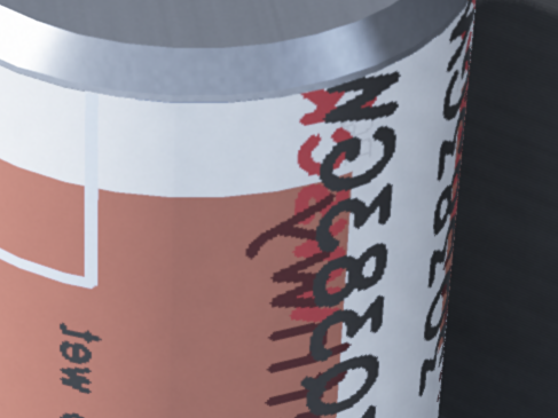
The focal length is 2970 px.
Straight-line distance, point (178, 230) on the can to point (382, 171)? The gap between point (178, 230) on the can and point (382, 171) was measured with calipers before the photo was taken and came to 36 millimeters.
36 millimeters

